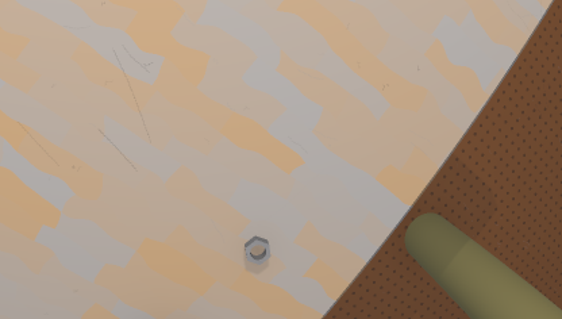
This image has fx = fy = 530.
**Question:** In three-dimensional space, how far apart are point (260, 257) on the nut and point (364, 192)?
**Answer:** Roughly 2 inches.

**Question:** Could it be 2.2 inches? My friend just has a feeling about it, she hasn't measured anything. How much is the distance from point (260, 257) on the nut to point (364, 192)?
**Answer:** That's roughly 2 inches.

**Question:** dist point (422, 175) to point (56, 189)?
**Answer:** My estimate is 5.9 inches.

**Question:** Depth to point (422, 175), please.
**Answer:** I'd estimate 8.6 inches.

